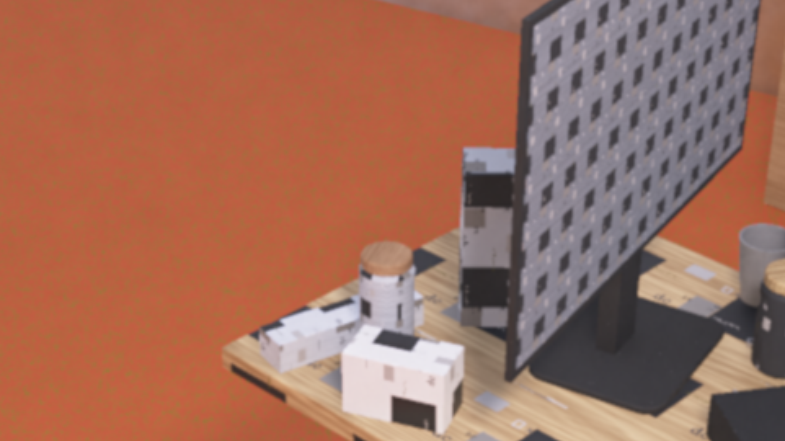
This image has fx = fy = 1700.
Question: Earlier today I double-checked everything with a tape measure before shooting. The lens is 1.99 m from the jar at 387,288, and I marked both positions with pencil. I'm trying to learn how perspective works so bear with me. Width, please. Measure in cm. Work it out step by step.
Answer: Depth = 199.0 cm (given)
Edges: (359, 289), (413, 289)
Size in the image = 413 - 359 = 54 px
Actual size = depth * size in the image / focal length = 199.0 * 54 / 1700 = 6.3 cm
